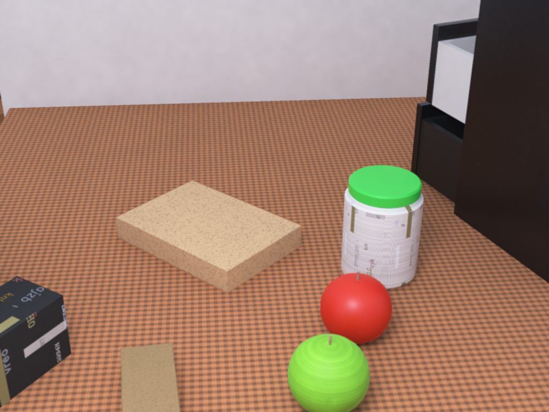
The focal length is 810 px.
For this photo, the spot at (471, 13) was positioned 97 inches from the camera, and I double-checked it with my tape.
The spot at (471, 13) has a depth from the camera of 97 inches.
